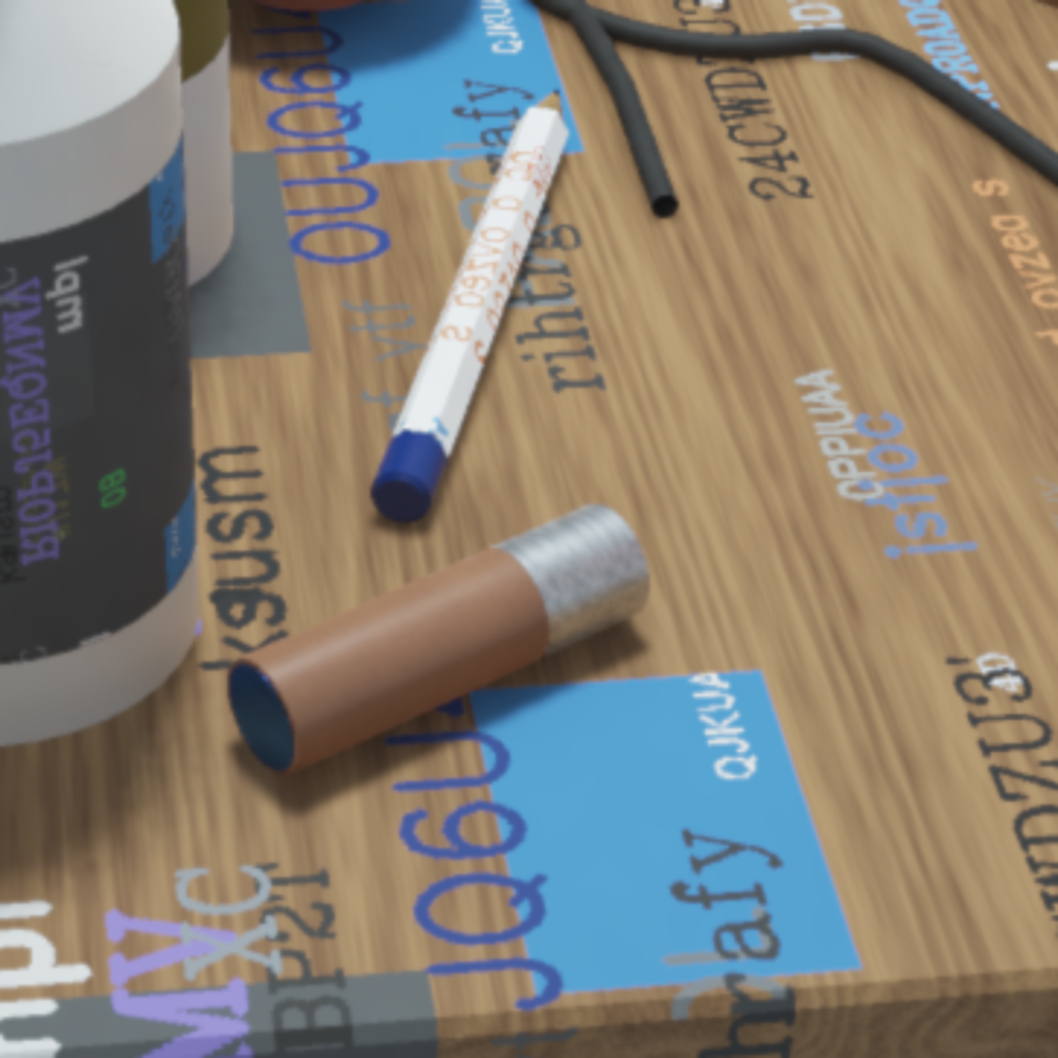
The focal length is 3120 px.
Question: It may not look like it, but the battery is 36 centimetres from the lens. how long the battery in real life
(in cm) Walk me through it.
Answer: Depth: about 36.0 cm (your figure)
Endpoints: (237, 728), (640, 549)
Size in the image = sqrt((640 - 237)^2 + (728 - 549)^2) = 441 px
Actual size = depth * size in the image / focal length = 36.0 * 441 / 3120 = 5.1 cm
